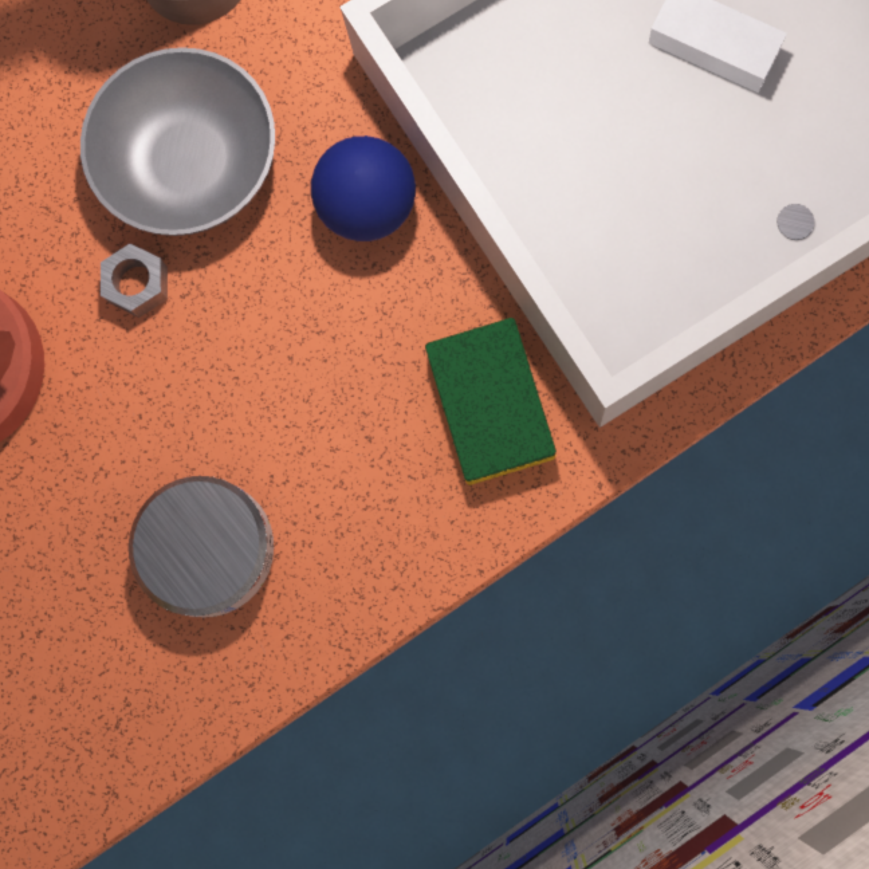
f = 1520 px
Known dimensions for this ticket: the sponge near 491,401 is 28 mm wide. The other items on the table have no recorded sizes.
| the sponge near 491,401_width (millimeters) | 28 |
